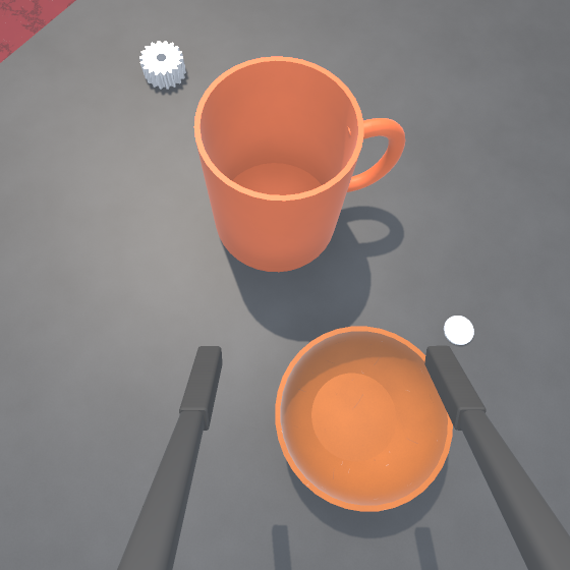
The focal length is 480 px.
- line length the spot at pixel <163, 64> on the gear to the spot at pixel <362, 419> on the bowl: 0.297 metres
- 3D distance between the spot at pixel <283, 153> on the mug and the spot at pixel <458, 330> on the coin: 0.174 metres
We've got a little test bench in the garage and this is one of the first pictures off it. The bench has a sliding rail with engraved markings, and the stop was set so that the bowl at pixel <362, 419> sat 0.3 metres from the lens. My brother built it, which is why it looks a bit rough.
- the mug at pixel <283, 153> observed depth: 0.342 metres
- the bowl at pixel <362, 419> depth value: 0.3 metres
